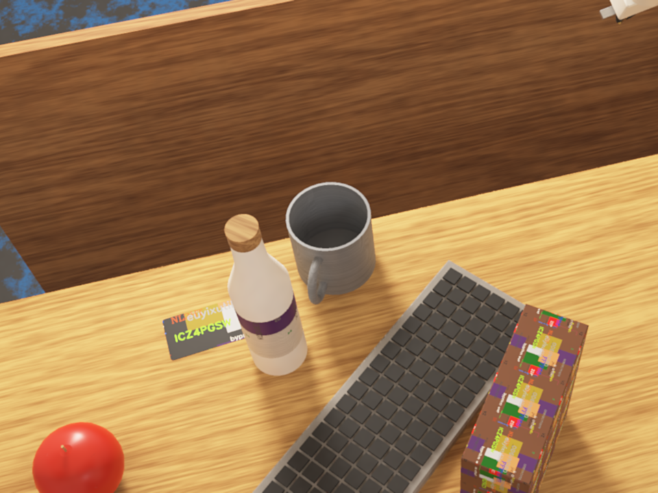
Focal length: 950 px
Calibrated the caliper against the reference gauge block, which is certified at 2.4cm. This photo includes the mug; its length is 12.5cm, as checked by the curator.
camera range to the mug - 111.8cm
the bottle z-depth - 90cm
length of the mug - 12.5cm
